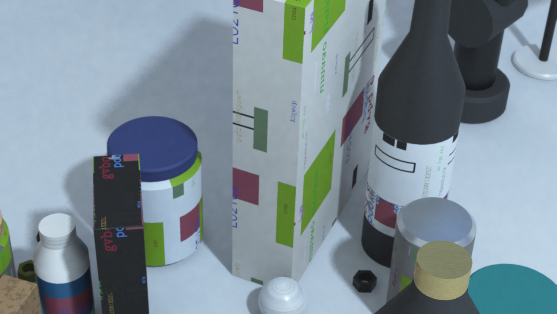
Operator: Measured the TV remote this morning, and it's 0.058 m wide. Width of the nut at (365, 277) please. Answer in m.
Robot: 0.022 m
